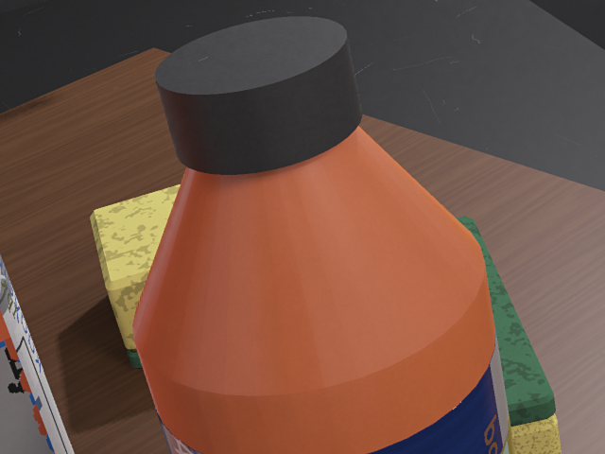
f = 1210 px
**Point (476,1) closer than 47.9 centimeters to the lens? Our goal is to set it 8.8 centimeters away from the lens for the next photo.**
No

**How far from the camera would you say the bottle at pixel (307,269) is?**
Looks like 17.9 centimeters.

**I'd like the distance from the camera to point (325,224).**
The depth is 18 centimeters.

